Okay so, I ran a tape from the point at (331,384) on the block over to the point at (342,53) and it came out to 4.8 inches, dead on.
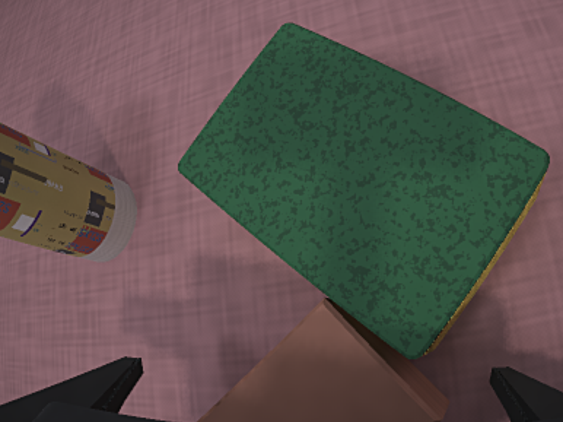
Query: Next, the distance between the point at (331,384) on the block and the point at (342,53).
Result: 4.8 inches
